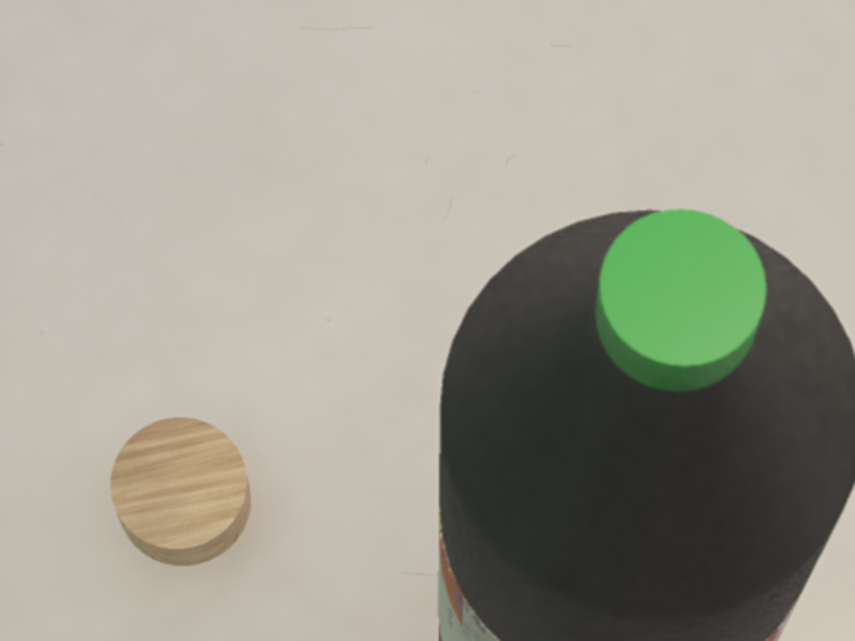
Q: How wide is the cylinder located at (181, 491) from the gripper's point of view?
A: 0.037 m
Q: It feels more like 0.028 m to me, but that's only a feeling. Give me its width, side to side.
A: 0.037 m
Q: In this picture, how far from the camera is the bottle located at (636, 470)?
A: 0.577 m
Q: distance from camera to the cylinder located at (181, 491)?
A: 0.832 m
